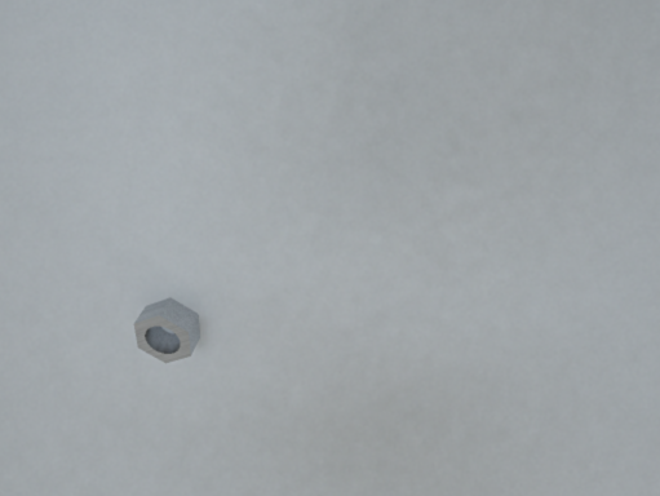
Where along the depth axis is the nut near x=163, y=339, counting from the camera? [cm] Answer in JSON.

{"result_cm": 15.8}

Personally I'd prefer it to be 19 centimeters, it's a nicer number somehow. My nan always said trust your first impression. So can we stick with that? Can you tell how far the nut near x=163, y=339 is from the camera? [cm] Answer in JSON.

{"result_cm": 15.8}

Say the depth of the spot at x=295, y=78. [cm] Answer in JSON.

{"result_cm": 11.6}

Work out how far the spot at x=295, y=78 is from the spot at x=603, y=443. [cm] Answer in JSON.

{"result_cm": 13.8}

